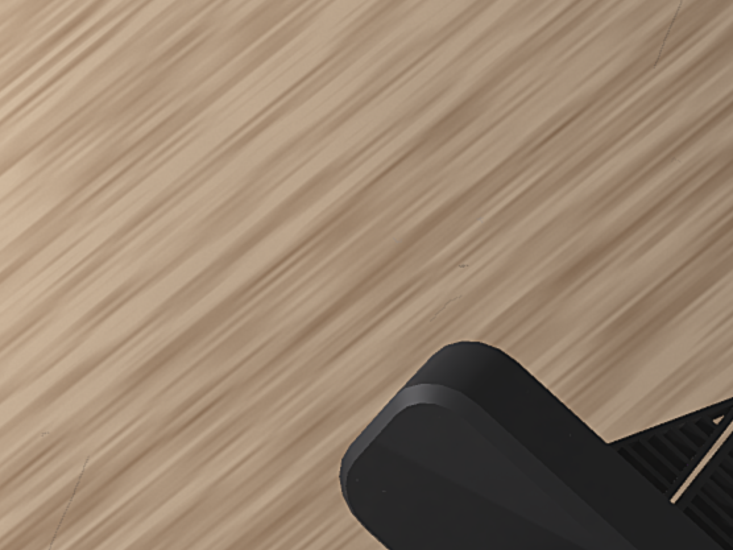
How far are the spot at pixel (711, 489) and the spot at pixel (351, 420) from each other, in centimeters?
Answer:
24.1 cm
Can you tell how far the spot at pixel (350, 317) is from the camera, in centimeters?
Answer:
137.3 cm
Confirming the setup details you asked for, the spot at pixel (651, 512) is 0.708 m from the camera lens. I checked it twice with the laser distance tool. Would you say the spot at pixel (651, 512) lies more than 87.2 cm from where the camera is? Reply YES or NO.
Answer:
NO
